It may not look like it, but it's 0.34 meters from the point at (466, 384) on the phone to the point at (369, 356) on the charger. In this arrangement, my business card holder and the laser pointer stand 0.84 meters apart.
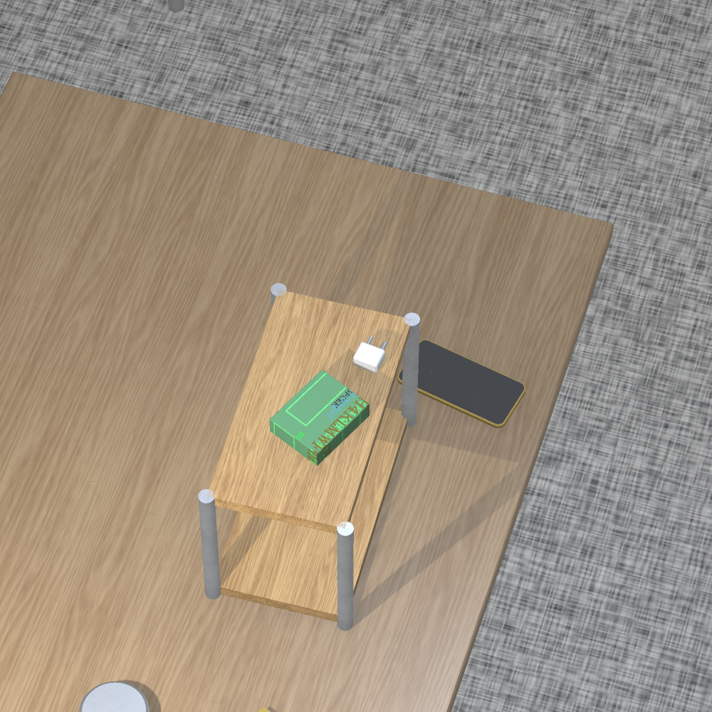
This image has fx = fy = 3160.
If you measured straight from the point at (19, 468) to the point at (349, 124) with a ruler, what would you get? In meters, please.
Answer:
1.65 m
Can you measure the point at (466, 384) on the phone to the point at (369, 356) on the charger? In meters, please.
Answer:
0.34 m
